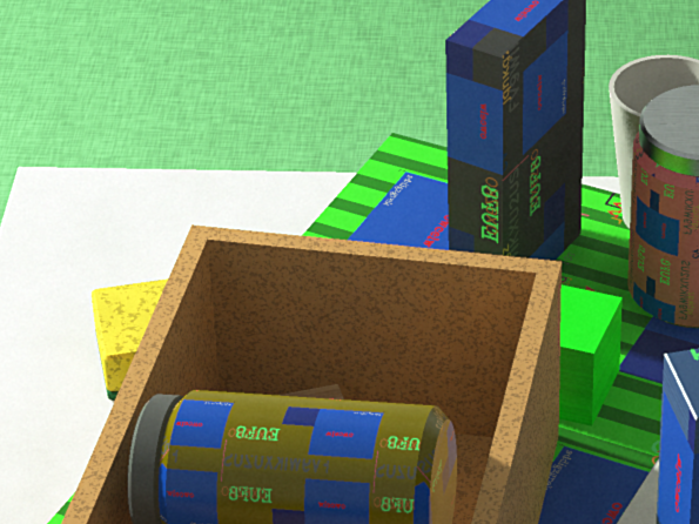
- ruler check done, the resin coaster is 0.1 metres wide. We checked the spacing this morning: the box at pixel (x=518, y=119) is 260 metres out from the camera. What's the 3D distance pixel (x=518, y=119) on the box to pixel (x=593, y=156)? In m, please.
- 1.32 metres
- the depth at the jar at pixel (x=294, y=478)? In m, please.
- 1.23 metres
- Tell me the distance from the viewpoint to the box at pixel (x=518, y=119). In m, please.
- 260 metres can't be right. It looks like about 1.49 metres.
